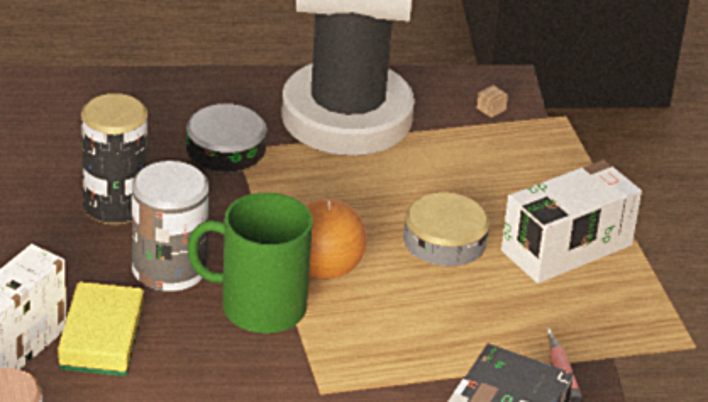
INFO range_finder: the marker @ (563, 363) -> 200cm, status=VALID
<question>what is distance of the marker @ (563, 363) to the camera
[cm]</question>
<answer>200cm, as you mentioned.</answer>
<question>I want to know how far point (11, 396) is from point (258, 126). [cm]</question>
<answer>Straight line: 56cm.</answer>
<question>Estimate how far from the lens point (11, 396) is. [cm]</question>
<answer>The camera is 176cm from point (11, 396).</answer>
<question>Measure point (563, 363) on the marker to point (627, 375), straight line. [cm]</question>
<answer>I get 126cm.</answer>
